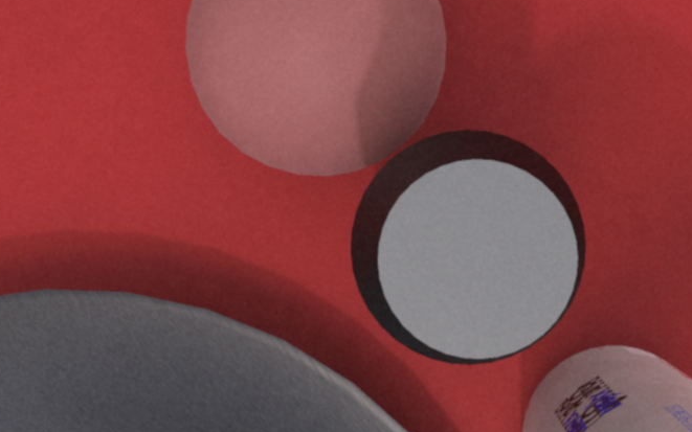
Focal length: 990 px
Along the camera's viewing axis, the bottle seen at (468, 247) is 0.148 m out.
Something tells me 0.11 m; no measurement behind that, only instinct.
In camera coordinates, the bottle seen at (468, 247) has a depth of 0.148 m.
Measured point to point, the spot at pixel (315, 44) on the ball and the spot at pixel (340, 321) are 0.097 m apart.
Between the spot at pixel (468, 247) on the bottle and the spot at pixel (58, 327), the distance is 0.167 m.
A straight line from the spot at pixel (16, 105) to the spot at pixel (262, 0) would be 0.107 m long.
